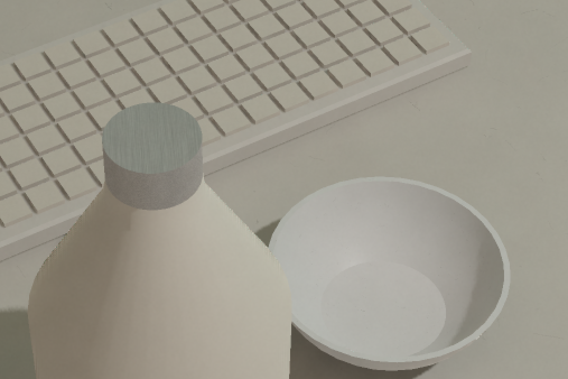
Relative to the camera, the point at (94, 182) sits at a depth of 89.4 cm.
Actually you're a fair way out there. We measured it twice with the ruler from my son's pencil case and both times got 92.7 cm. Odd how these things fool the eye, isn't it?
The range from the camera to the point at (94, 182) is 92.7 cm.
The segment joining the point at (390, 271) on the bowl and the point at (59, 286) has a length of 37.2 cm.
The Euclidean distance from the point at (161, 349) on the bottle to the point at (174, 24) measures 50.1 cm.
